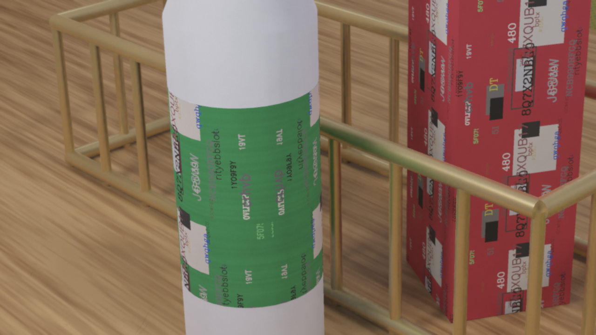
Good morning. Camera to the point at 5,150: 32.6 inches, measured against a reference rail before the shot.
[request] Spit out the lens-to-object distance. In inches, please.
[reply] 32.6 inches.
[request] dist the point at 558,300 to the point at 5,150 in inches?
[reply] 15.1 inches.
